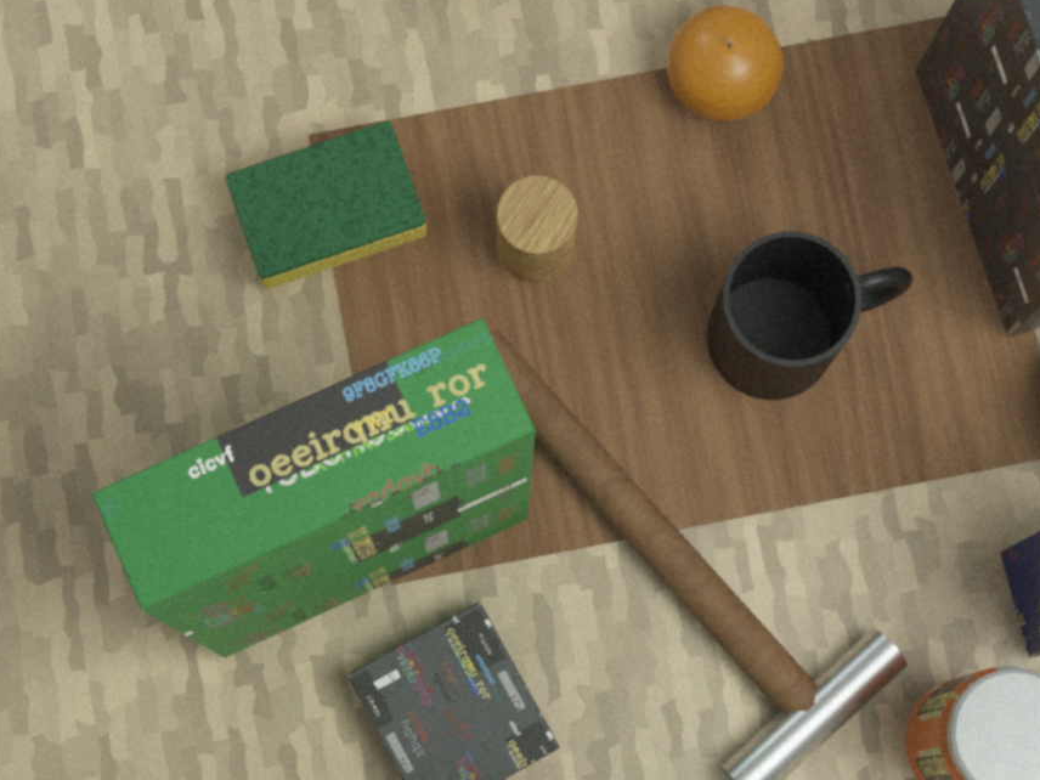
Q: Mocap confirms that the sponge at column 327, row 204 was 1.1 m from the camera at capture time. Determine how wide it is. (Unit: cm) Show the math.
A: Depth ≈ 110.0 cm (from the question)
Edge pixels: (308, 147), (346, 261)
Span in the image = √((346 − 308)² + (261 − 147)²) = 120 px
Focal length ≈ 2390 px
True span = depth × span in the image ÷ focal length = 110.0 × 120 ÷ 2390 = 5.5 cm
